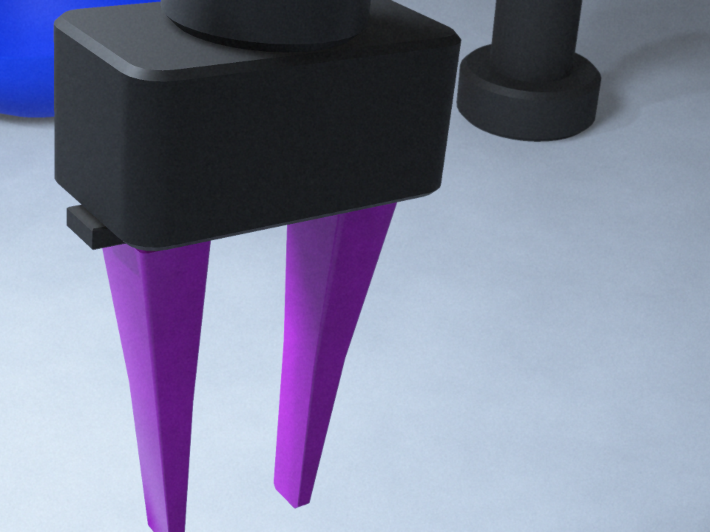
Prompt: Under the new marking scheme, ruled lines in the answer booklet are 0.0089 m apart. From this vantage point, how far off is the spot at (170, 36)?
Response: 0.318 m

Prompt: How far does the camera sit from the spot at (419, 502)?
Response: 0.546 m

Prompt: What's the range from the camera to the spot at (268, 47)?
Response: 0.313 m

